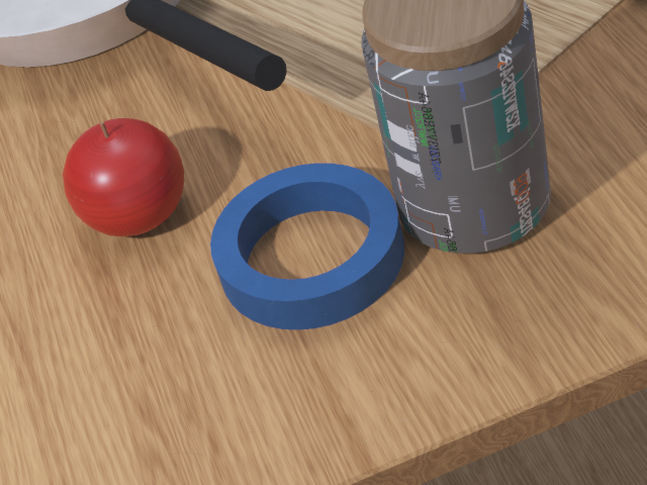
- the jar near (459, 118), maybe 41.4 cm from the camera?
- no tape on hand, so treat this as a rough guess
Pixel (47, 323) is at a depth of 79.1 cm.
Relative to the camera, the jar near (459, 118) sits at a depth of 68.7 cm.
